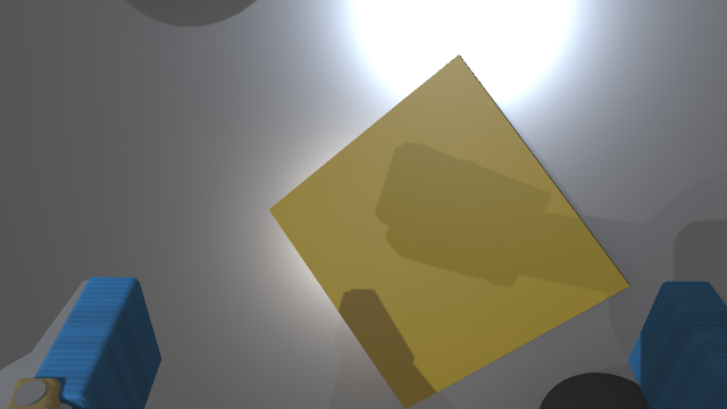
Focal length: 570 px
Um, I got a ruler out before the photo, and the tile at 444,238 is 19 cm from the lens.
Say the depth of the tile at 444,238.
19 cm
